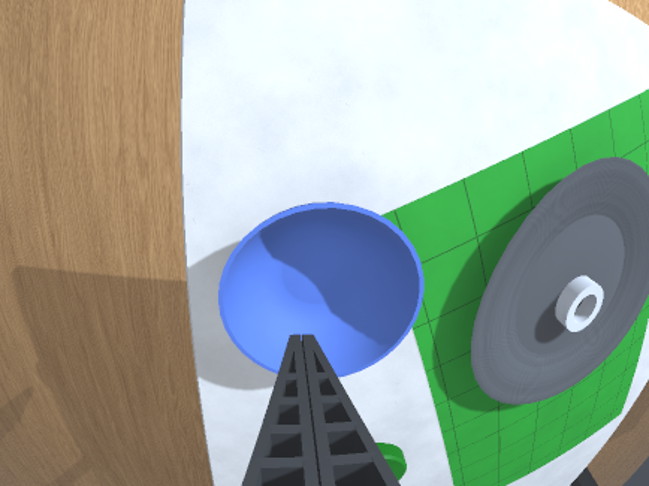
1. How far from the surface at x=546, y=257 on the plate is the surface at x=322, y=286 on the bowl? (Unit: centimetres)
19.9 cm.
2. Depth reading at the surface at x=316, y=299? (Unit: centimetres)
26.5 cm.
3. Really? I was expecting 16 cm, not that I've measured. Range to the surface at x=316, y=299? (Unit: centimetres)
26.5 cm.
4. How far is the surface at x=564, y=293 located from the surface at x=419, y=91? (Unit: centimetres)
23.5 cm.
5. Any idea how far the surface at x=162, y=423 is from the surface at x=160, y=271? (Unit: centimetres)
80.2 cm.
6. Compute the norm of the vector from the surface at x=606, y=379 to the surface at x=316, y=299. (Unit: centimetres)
45.6 cm.
